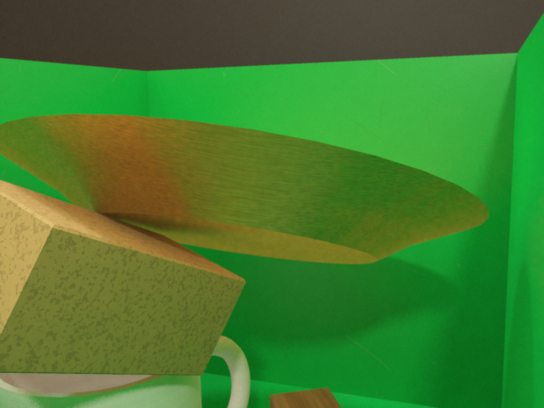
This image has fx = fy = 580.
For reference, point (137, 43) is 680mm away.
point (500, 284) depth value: 327mm
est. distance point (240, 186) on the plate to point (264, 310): 221mm
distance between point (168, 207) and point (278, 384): 235mm
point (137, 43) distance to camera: 680mm
